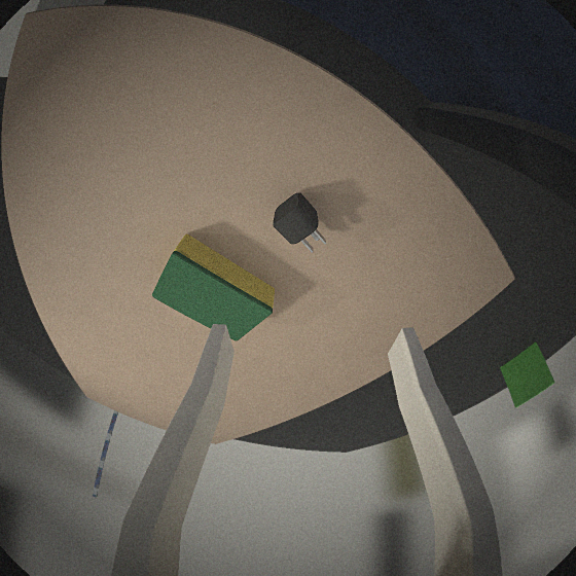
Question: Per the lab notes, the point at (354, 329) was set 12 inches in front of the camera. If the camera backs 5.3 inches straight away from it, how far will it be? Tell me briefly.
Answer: It works out to 17.3 inches.

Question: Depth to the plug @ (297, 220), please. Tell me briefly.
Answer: 6.5 inches from the camera.

